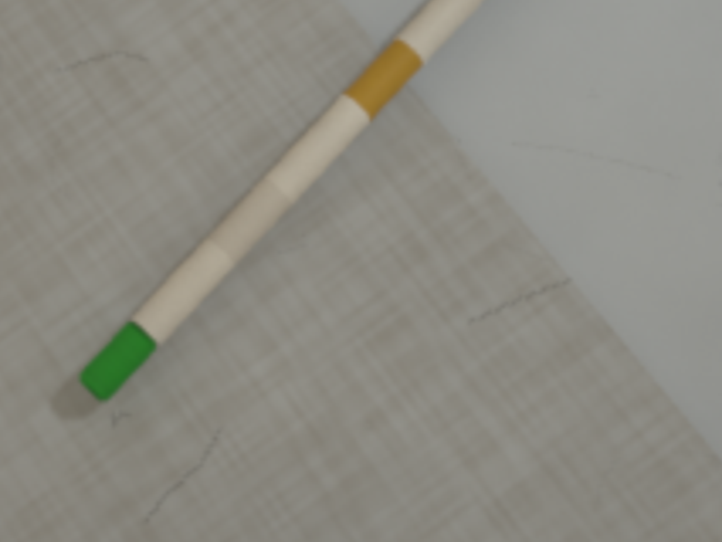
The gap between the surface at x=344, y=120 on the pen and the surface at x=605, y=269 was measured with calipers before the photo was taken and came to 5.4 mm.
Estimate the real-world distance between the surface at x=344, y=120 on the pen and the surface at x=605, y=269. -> Roughly 5.4 cm. The 5.4 mm figure must have the wrong number or unit.
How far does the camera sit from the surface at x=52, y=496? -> The surface at x=52, y=496 sits about 20.3 cm away.
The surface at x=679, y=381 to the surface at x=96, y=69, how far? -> Roughly 12.1 cm.
